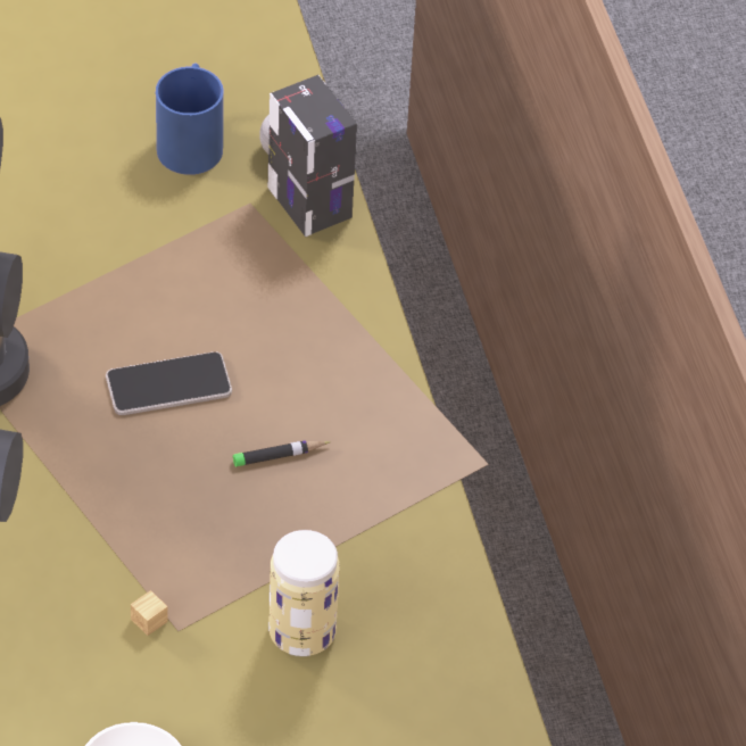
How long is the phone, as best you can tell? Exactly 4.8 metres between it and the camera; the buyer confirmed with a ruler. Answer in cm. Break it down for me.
Depth = 480.0 cm (from the question)
Opposite edges: (111, 393), (226, 373)
Apparent size = √((226 - 111)² + (393 - 373)²) = 117 px
Focal length ≈ 3160 px
Physical size = depth × apparent size / focal length = 480.0 × 117 / 3160 = 17.8 cm
